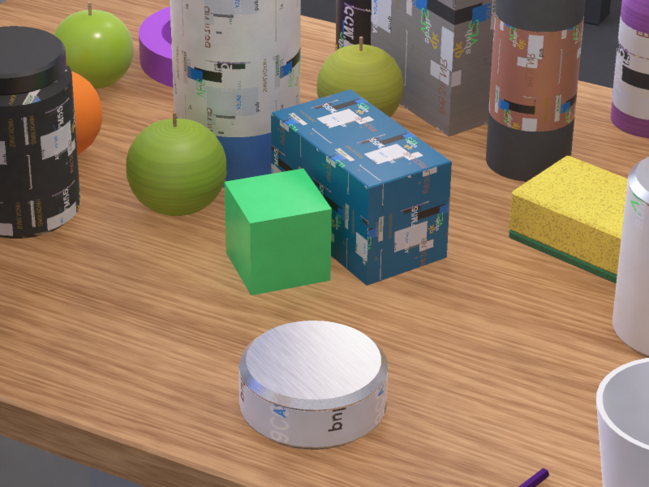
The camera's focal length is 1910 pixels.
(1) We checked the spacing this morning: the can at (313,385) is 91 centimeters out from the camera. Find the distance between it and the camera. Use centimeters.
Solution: 91
